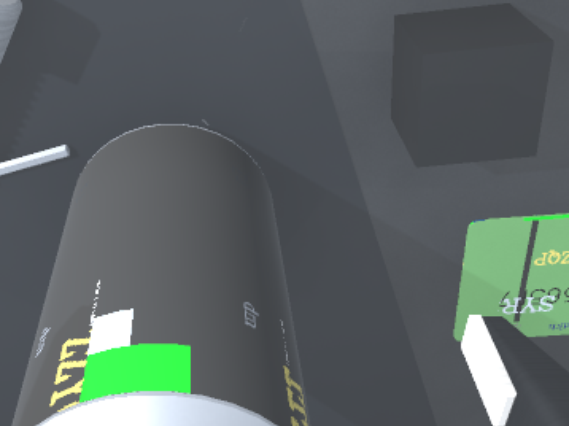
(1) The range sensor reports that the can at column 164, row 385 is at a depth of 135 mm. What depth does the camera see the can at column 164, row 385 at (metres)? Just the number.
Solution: 0.135
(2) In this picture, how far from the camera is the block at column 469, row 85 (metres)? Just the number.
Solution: 0.202
